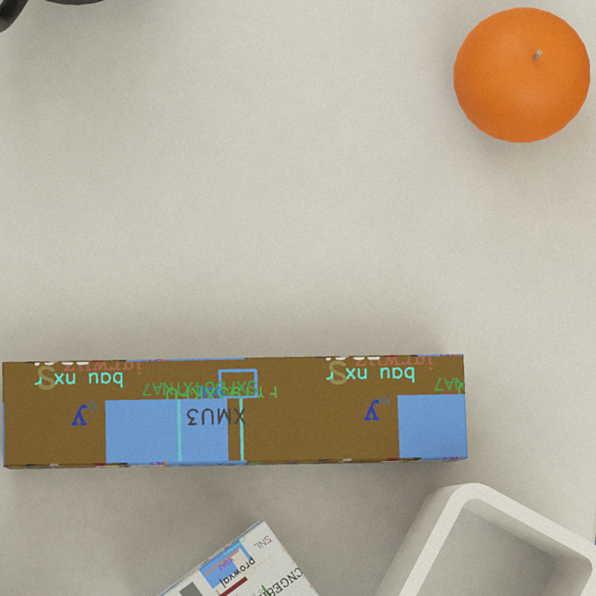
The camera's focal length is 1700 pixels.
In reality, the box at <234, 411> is 5 centimeters wide.
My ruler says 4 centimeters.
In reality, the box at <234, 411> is 4 centimeters wide.
